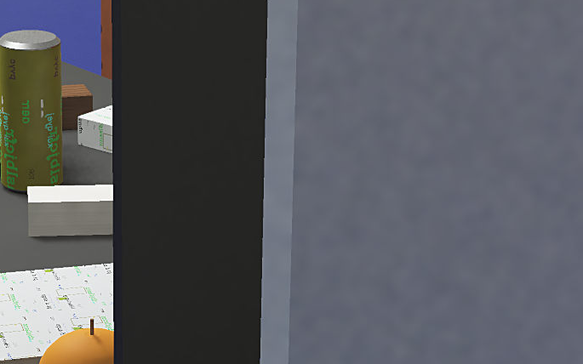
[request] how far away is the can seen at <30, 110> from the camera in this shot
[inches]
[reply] 62.2
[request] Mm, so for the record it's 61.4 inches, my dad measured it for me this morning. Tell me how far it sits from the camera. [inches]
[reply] 61.4
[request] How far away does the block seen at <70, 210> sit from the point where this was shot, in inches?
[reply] 58.7
